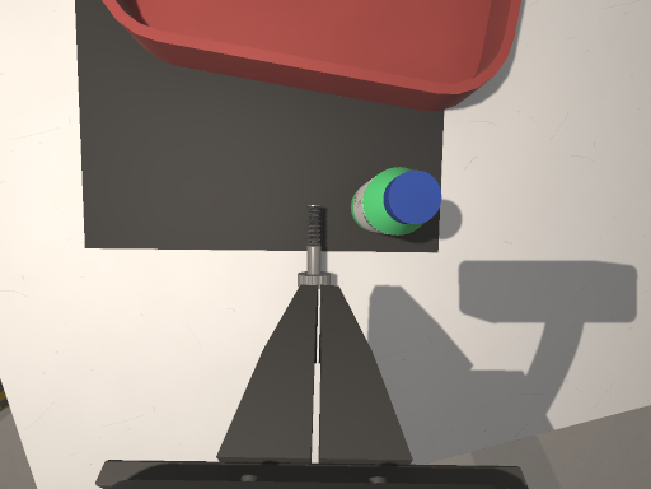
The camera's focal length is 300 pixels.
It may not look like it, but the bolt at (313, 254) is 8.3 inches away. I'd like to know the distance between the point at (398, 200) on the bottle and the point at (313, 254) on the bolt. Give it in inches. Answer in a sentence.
The point at (398, 200) on the bottle and the point at (313, 254) on the bolt are 3.4 inches apart.
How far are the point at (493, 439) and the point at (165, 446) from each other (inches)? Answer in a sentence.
As the crow flies, the point at (493, 439) to the point at (165, 446) is 10.3 inches.
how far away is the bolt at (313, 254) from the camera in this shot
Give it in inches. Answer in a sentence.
Along the camera's viewing axis, the bolt at (313, 254) is 8.3 inches out.
